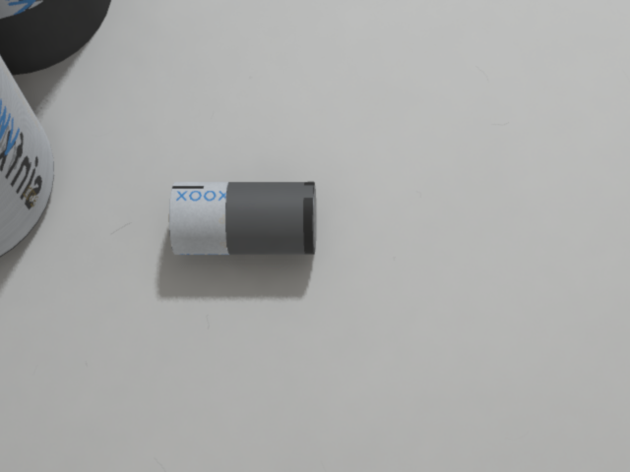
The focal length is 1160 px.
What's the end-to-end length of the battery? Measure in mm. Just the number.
50
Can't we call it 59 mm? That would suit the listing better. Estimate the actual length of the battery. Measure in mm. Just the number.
50
